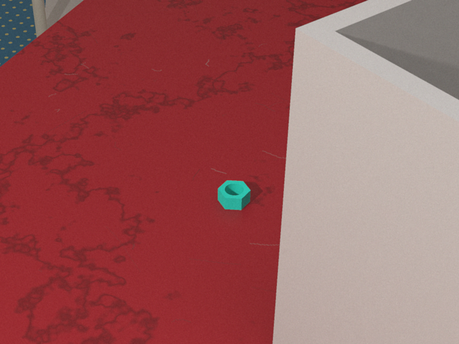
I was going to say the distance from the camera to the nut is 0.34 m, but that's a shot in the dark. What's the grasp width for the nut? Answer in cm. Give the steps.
Distance ~ 49.6 cm
Edge pixels: (218, 194), (250, 196)
Size in the image = sqrt((250 - 218)**2 + (196 - 194)**2) = 32 px
Focal length ~ 880 px
Physical size = distance * size in the image / focal length = 49.6 * 32 / 880 = 1.8 cm
